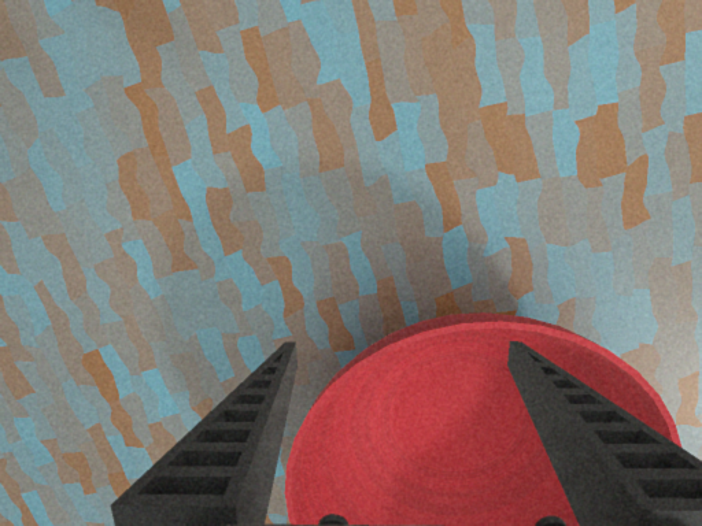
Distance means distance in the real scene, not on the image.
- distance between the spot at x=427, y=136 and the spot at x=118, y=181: 6.3 inches
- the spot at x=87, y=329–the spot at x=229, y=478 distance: 9 inches
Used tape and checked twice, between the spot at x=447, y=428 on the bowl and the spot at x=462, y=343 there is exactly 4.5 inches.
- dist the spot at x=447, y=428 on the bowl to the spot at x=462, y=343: 4.5 inches
